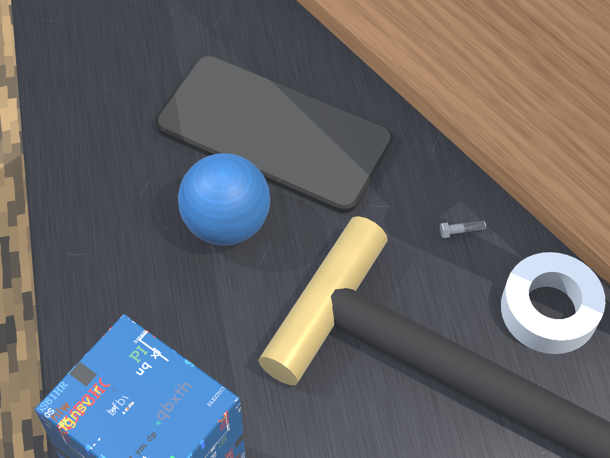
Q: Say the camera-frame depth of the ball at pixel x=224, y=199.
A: Around 26.4 inches.
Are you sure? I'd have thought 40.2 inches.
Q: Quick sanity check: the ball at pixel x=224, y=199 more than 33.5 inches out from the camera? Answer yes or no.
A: No.
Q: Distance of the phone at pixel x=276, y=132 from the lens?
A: Around 29.5 inches.
